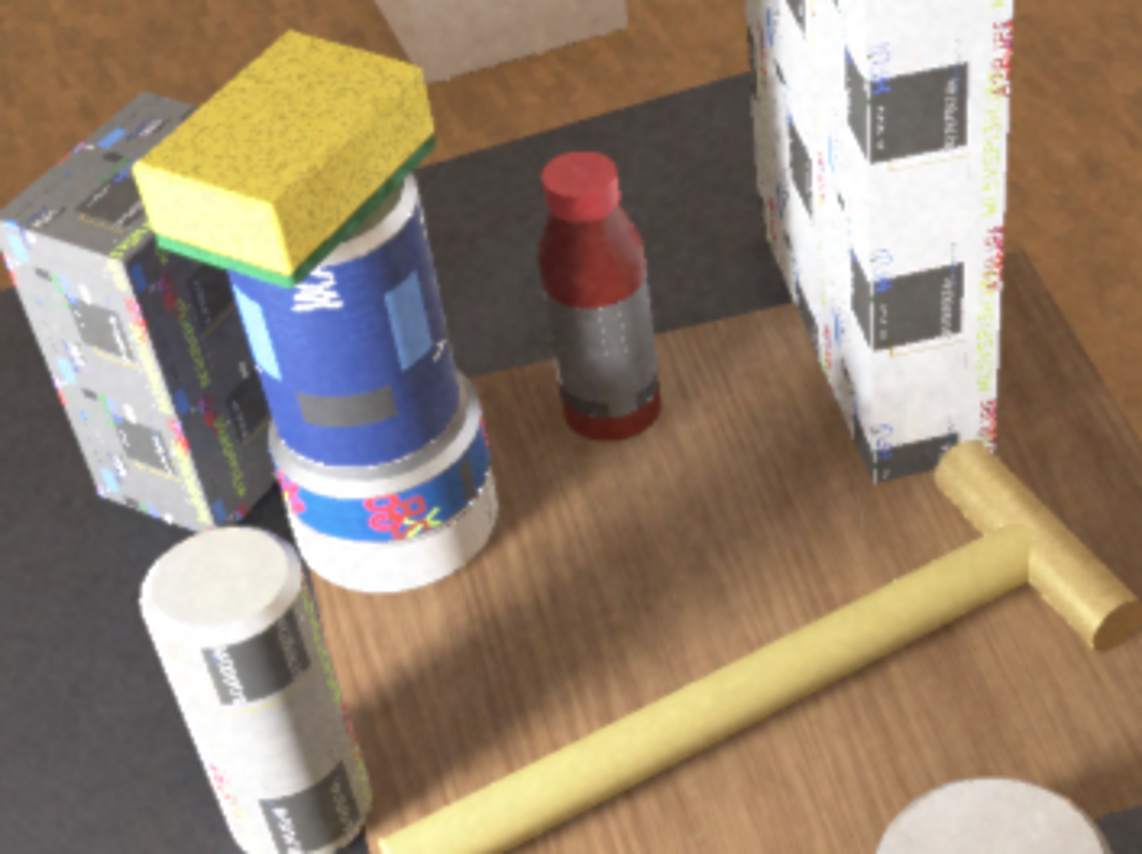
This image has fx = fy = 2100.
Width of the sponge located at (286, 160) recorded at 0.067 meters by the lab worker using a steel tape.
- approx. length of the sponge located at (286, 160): 0.1 meters
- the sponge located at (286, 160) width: 0.067 meters
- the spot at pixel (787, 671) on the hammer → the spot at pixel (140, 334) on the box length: 0.281 meters
